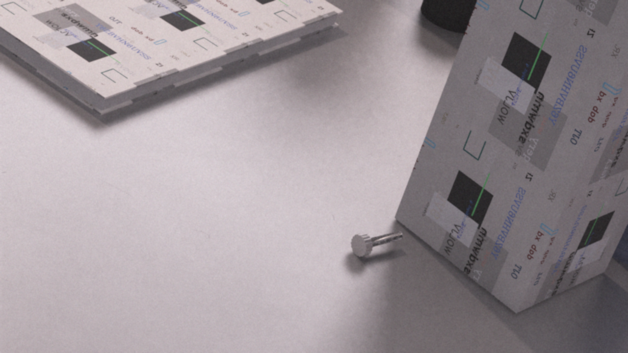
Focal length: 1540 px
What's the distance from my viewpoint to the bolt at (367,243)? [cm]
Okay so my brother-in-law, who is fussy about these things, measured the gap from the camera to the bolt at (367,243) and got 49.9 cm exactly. 49.9 cm
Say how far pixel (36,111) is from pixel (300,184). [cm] approximately 9.3 cm
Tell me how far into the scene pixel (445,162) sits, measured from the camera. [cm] approximately 50.7 cm
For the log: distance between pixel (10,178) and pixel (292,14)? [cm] approximately 17.5 cm
